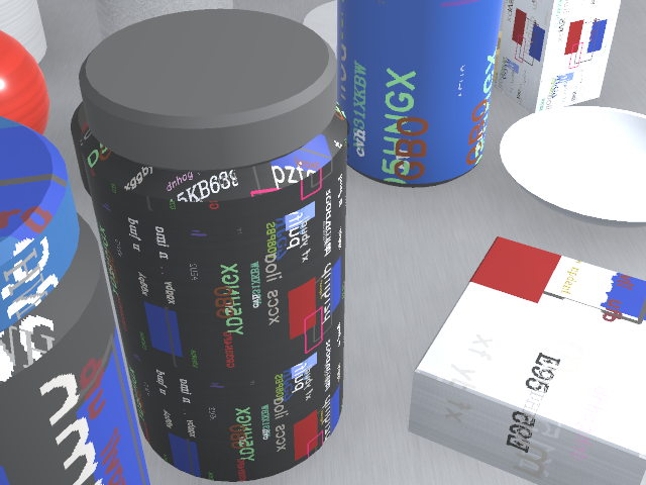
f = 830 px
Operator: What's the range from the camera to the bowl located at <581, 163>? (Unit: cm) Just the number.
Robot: 40.9
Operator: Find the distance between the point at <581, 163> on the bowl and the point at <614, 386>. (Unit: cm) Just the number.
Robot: 17.6
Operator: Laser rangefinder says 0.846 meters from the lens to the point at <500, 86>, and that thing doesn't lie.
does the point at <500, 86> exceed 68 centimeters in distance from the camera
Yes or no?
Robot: Yes
